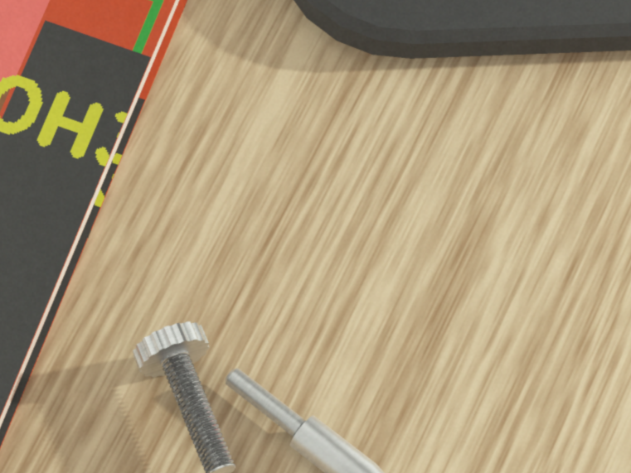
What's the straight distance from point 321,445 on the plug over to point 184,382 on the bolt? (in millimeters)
roughly 29 mm
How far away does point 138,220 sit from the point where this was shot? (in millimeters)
roughly 627 mm
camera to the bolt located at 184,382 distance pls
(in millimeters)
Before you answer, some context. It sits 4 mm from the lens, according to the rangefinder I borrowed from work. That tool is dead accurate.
Roughly 602 mm. The 4 mm figure must have the wrong number or unit.
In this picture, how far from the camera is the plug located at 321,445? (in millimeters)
roughly 601 mm
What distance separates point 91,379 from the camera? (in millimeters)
roughly 610 mm
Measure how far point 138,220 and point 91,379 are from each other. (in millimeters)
roughly 36 mm
